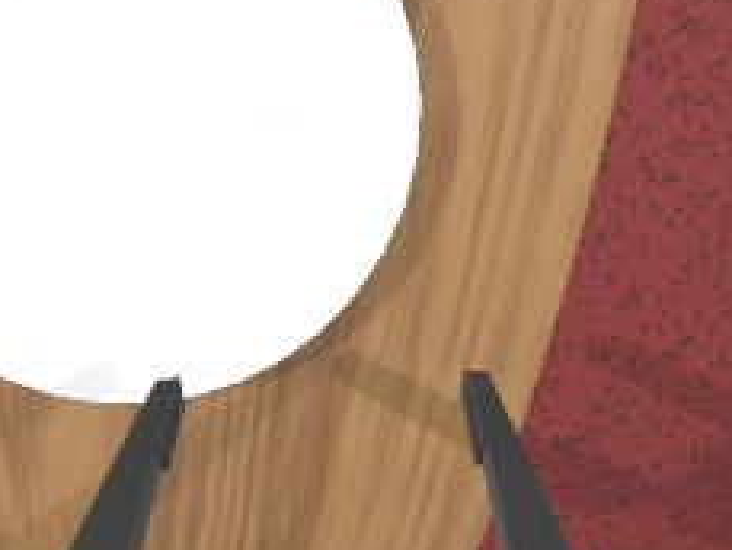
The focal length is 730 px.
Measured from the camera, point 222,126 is 199mm away.
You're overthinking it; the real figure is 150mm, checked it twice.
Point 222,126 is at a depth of 150mm.
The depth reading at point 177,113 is 147mm.
